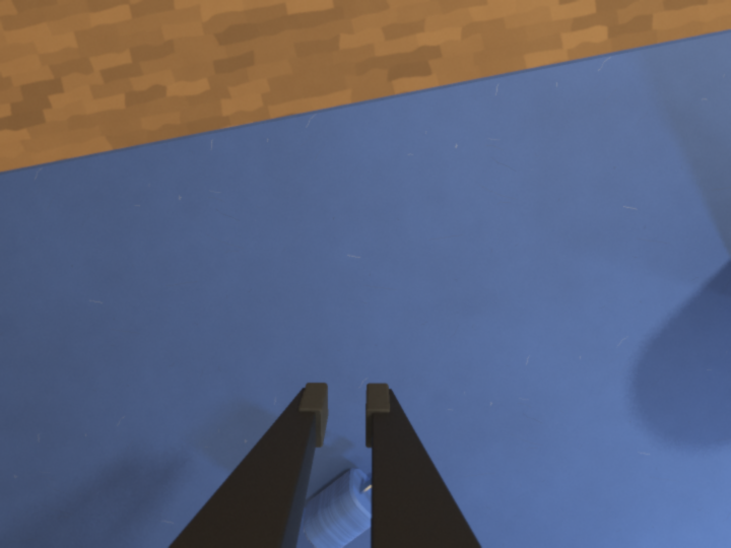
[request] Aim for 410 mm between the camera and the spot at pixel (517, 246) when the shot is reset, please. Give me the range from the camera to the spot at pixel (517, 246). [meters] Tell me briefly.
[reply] The spot at pixel (517, 246) has a depth from the camera of 0.303m.
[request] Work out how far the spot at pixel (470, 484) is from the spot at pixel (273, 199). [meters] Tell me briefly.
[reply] From the spot at pixel (470, 484) to the spot at pixel (273, 199) it is 0.24m.
